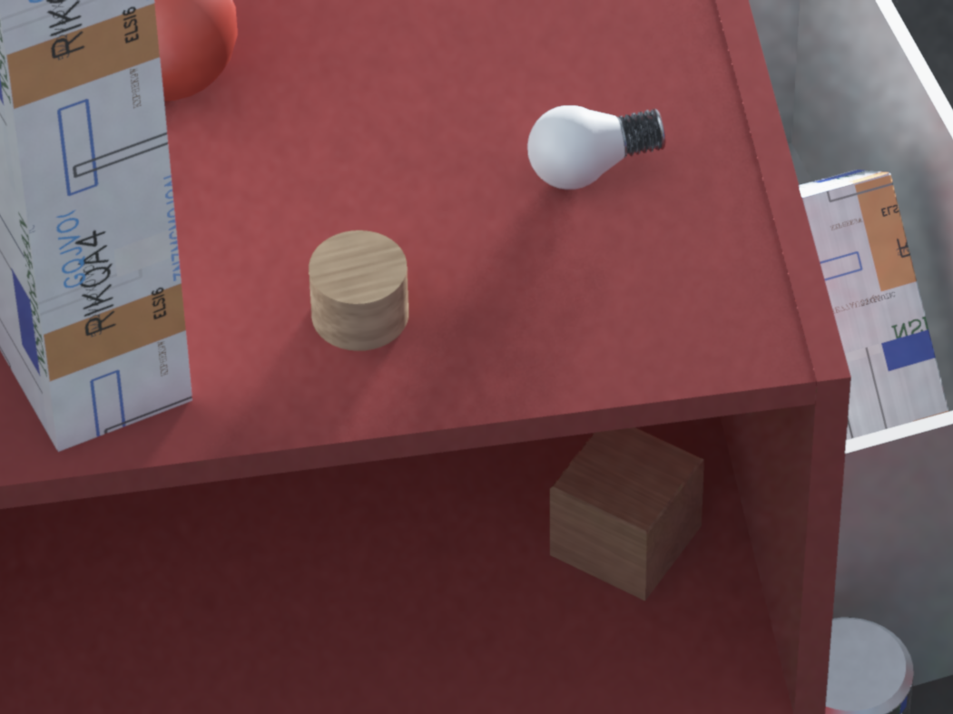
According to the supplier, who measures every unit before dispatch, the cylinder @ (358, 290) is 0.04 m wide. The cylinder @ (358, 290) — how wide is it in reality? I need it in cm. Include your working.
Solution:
Actual span = 4.0 cm, as given
No estimate is needed, so the answer is 4.0 cm.
